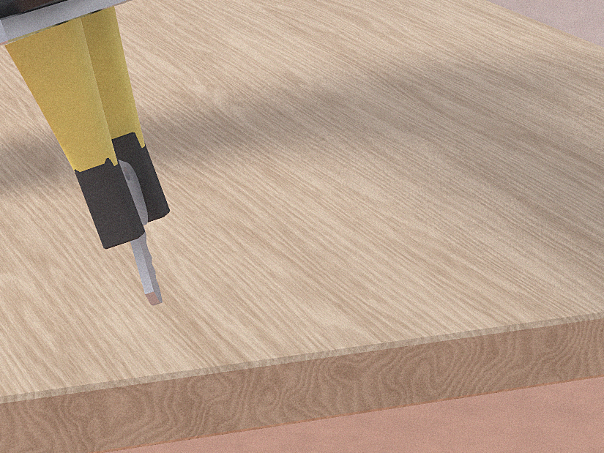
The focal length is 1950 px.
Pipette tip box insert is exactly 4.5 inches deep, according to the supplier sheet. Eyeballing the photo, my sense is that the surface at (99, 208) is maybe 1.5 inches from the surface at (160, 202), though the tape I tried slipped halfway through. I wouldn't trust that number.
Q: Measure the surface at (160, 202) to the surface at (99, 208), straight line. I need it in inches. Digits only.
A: 1.3
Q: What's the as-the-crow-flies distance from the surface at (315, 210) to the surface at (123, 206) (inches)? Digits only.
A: 16.8
